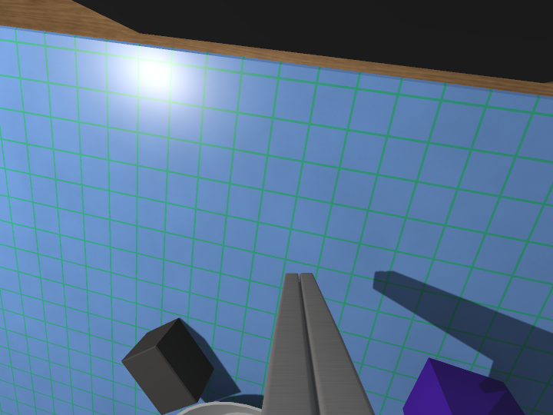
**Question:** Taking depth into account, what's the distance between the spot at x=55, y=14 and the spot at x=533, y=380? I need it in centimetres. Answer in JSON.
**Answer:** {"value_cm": 147.9}

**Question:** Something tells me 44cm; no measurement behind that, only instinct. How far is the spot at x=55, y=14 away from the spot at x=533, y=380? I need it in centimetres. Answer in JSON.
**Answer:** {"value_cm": 147.9}

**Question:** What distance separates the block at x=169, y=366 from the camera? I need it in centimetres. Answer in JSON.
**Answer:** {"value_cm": 22.6}

